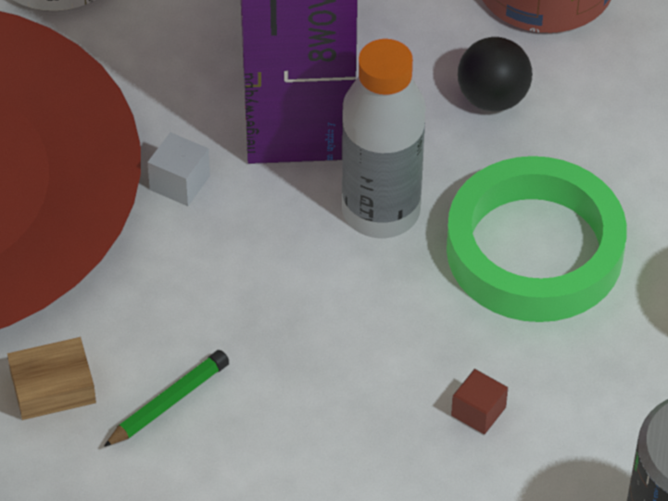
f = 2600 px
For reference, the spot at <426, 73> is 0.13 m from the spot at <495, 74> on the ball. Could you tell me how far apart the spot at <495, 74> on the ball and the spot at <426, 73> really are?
0.13 m
